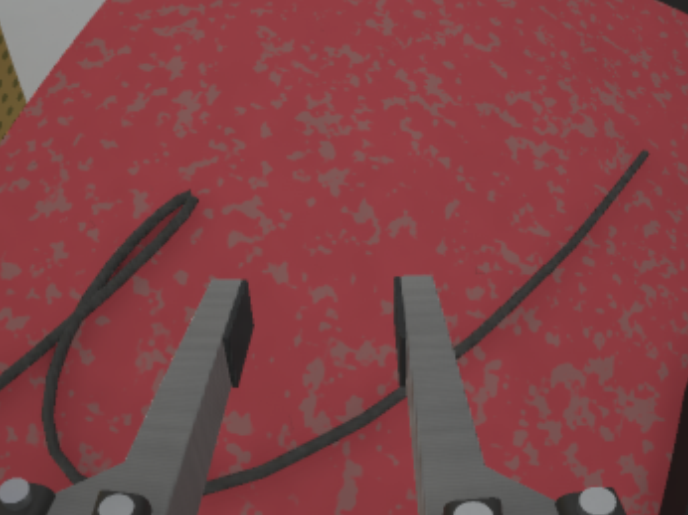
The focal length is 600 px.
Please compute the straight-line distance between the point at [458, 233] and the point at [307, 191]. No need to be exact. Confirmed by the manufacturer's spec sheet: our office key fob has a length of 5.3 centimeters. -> 7 centimeters
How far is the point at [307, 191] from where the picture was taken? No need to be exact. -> 27 centimeters
